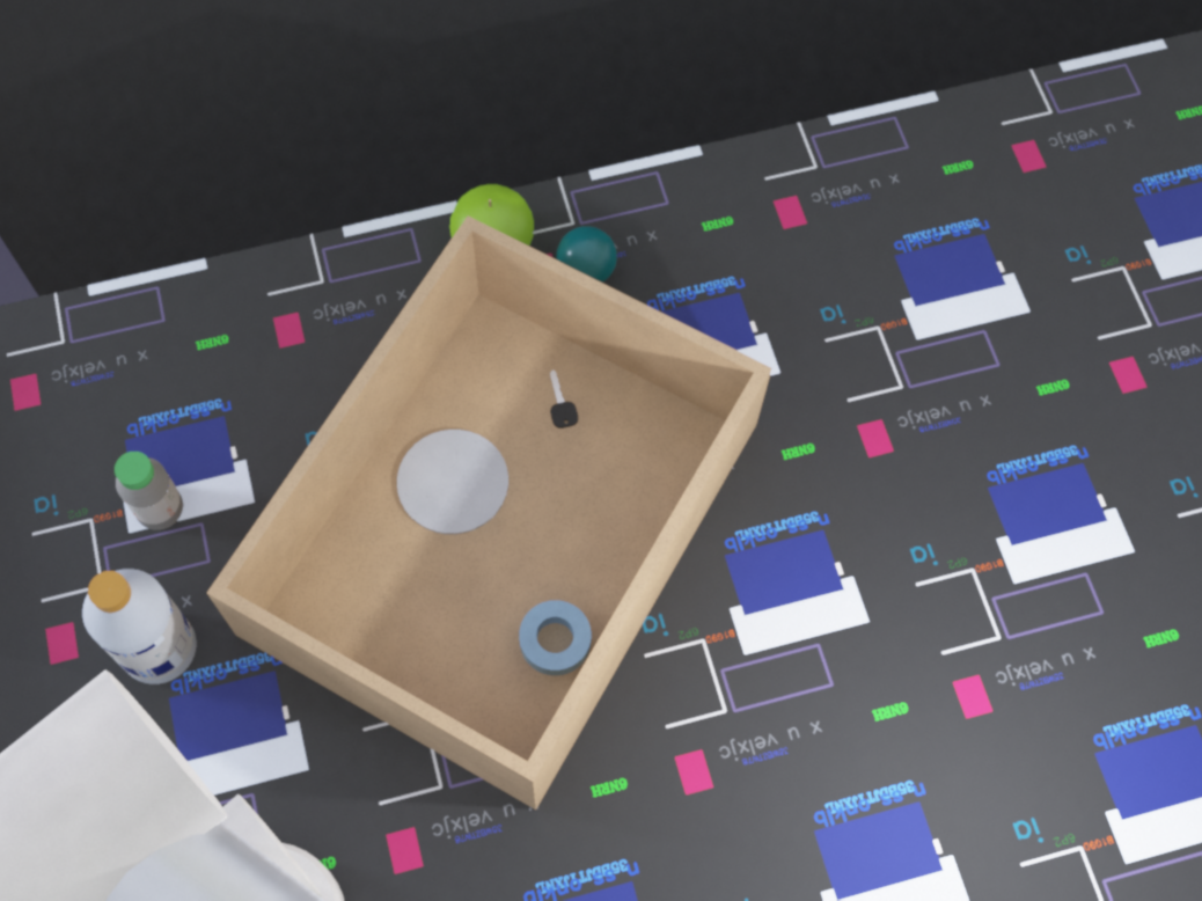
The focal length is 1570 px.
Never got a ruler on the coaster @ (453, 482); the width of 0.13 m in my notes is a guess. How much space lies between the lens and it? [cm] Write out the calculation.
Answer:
Physical span ≈ 9.9 cm
Edges: (397, 482), (507, 482)
Apparent span = 507 - 397 = 110 px
Depth = focal length · physical span / apparent span = 1570 · 9.9 / 110 = 141.3 cm
